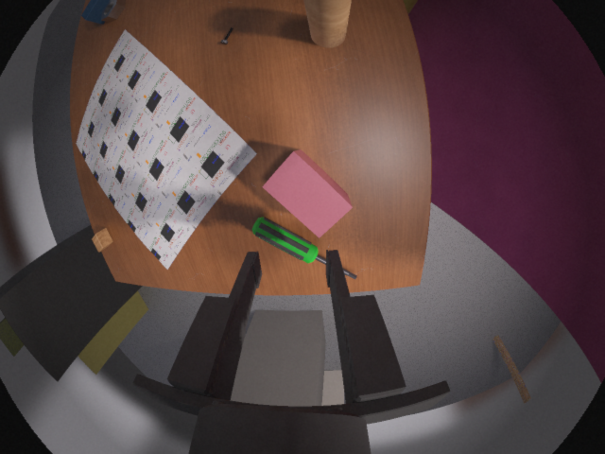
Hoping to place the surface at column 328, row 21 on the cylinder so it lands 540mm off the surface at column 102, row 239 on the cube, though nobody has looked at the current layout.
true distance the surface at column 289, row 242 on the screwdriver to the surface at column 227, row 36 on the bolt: 210mm
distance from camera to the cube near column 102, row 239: 231mm
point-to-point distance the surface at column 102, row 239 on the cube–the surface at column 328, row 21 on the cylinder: 402mm
